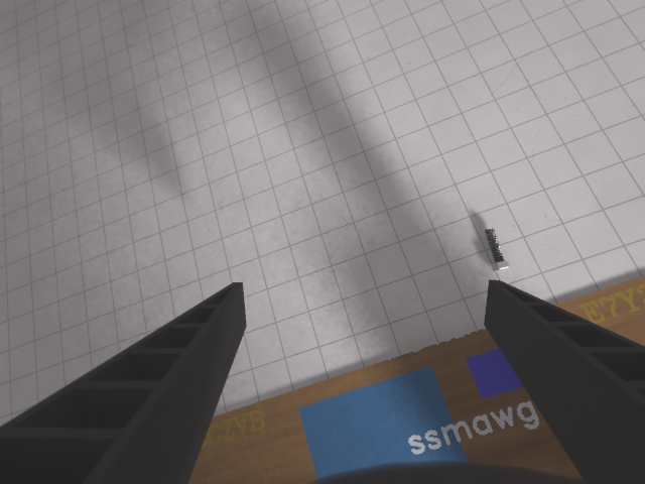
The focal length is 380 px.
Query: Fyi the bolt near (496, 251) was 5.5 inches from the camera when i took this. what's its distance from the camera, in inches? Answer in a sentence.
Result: The camera is separated from the bolt near (496, 251) by 5.5 inches.
